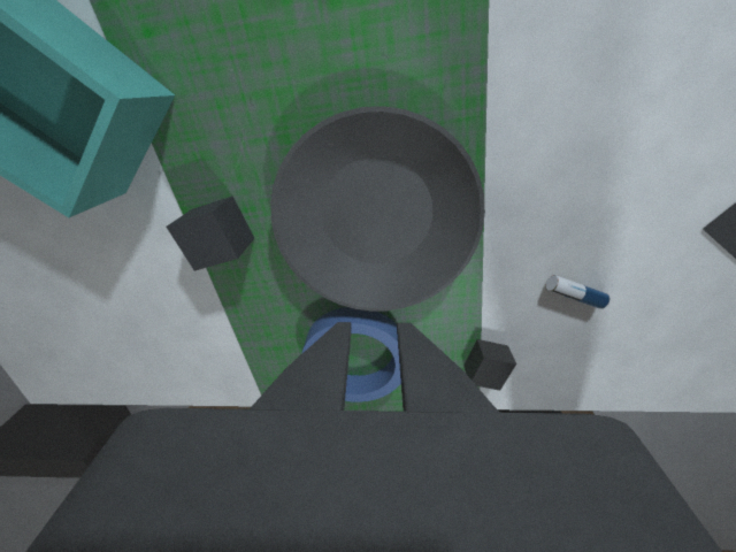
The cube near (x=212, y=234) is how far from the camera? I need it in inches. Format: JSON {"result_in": 9.3}
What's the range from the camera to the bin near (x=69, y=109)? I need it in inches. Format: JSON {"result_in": 9.1}
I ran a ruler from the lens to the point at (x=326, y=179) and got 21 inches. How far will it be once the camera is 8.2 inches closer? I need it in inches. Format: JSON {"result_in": 12.8}
